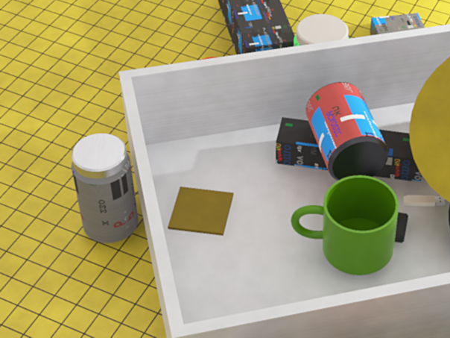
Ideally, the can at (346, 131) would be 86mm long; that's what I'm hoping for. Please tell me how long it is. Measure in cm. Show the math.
Distance: about 118.9 cm
Edges: (324, 86), (365, 175)
Span in the image = sqrt((365 - 324)^2 + (175 - 86)^2) = 98 px
Focal length: about 990 px
Real span = distance * span in the image / focal length = 118.9 * 98 / 990 = 11.8 cm
